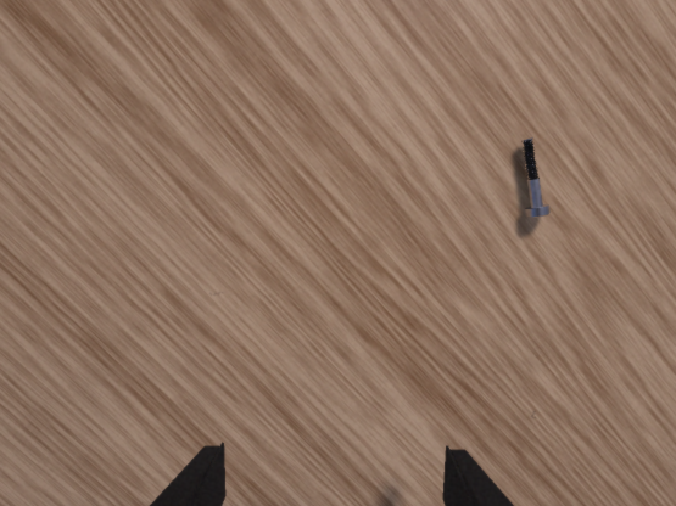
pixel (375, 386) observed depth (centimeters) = 11
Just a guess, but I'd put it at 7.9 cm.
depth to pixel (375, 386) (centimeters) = 11
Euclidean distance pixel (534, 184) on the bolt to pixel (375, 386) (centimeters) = 6.9
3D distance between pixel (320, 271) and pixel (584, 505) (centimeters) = 10.8
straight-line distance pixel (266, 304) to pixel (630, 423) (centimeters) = 11.2
